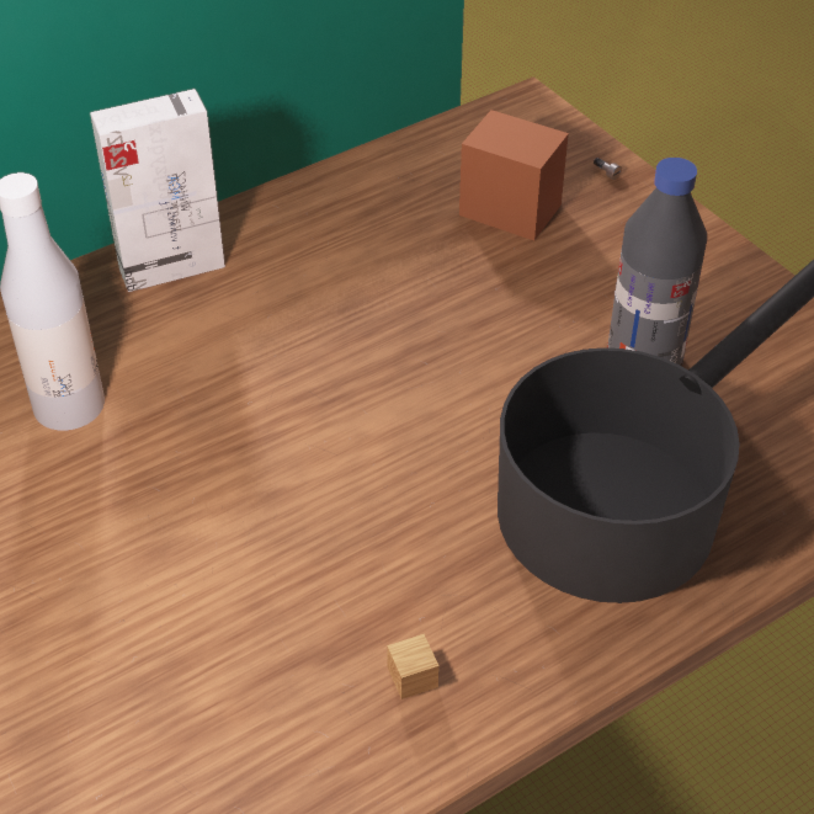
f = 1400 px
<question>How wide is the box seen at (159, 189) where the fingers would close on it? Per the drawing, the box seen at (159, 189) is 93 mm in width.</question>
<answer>No need to estimate: it's 93 mm.</answer>
